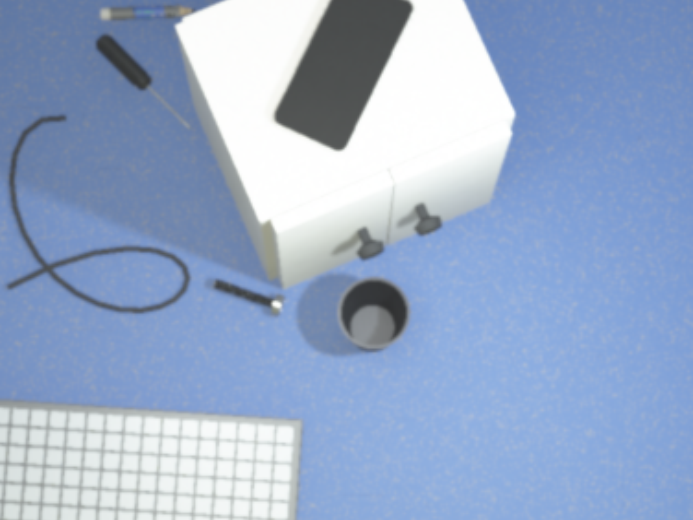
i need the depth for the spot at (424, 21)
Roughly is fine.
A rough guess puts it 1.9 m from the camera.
2.2 m.
